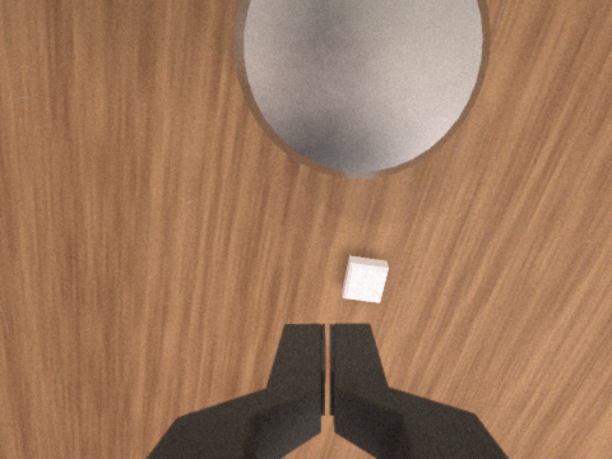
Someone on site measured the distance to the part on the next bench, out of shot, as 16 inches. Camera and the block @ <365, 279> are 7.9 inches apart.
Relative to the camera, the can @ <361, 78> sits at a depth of 5.5 inches.
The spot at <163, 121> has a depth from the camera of 7.2 inches.
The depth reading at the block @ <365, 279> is 7.9 inches.
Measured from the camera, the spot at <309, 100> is 5.6 inches away.
